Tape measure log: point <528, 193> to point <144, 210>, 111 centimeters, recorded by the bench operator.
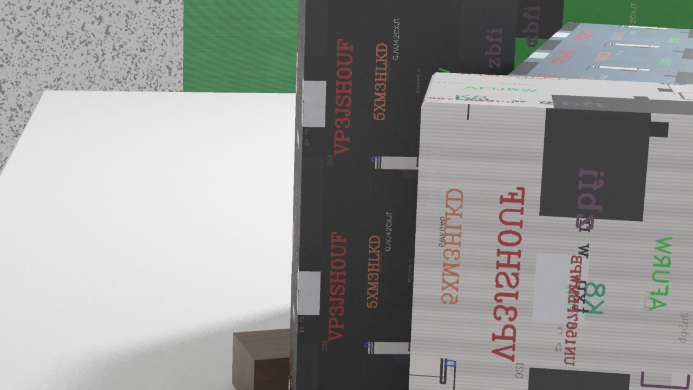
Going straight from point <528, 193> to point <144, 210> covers 111 centimeters.
